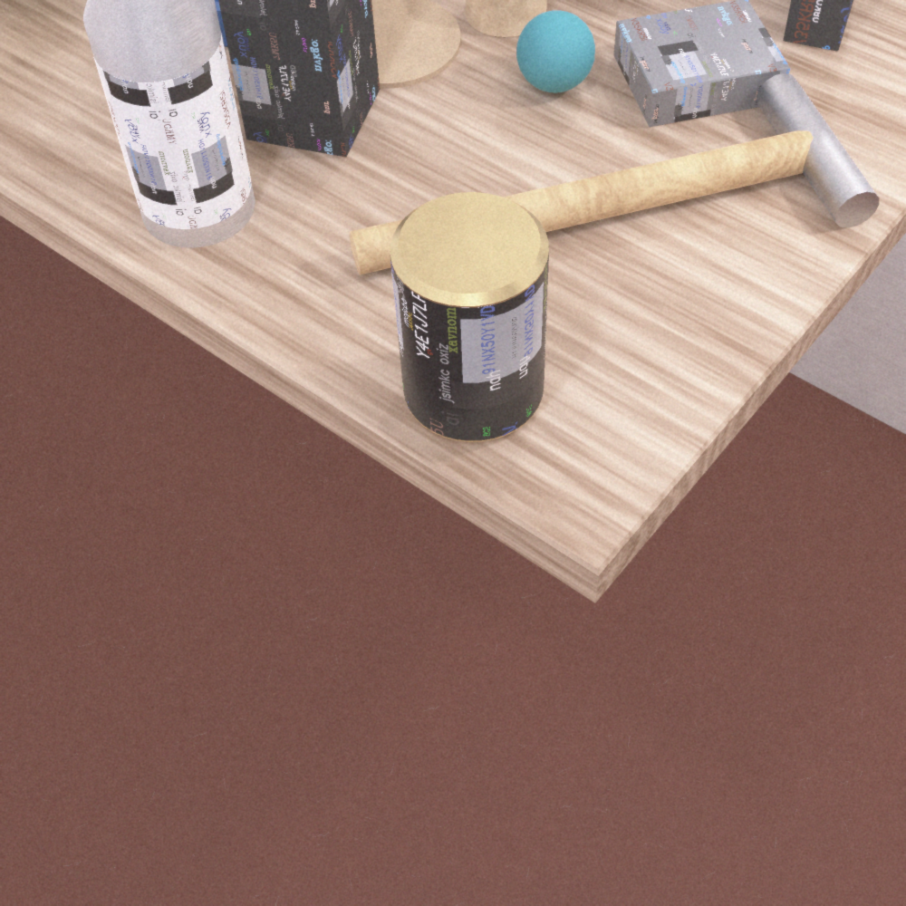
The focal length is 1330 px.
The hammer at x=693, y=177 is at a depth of 764 millimeters.
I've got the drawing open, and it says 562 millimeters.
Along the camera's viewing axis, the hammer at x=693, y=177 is 562 millimeters out.
